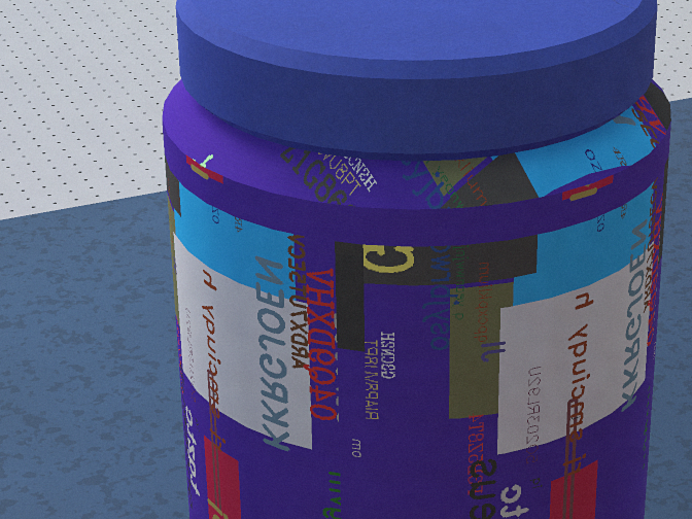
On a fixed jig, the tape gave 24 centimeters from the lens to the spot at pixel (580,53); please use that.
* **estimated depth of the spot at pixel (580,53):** 24 centimeters
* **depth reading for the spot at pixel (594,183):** 25 centimeters
